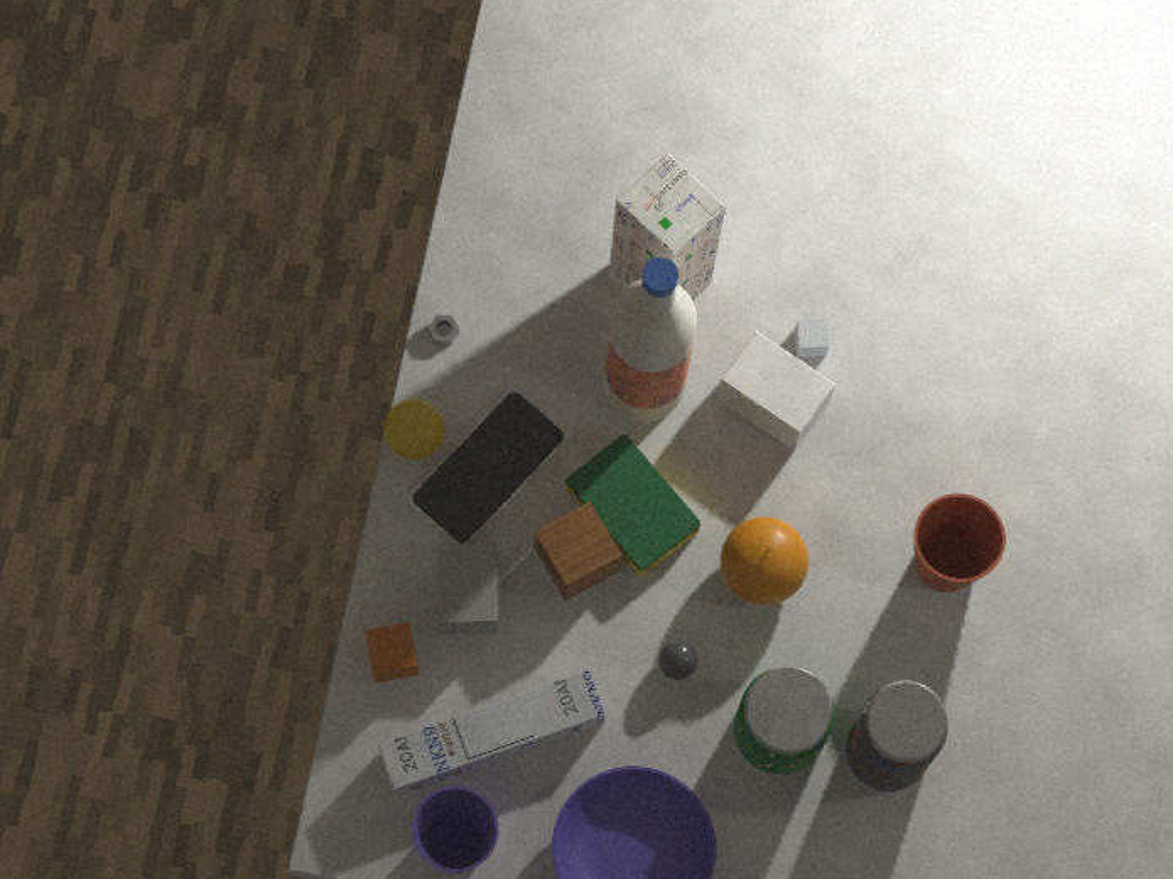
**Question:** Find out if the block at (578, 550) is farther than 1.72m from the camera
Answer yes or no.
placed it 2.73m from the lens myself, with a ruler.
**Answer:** yes

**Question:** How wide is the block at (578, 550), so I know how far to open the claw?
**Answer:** For the block at (578, 550), the width is 0.06m.

